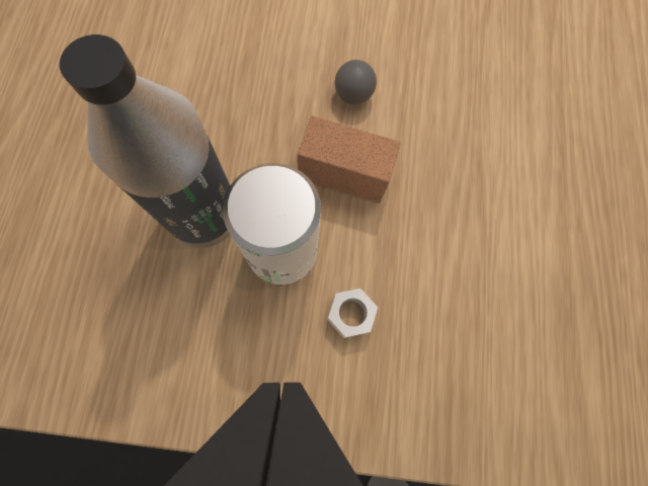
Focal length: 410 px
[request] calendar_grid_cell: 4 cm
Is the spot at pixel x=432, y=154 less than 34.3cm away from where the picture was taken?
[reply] No.
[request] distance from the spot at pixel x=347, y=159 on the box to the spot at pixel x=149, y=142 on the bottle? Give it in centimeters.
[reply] 17.9
